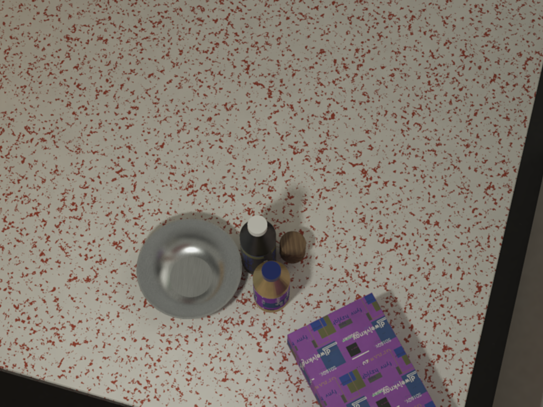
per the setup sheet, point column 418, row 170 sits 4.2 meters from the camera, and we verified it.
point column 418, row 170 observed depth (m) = 4.2
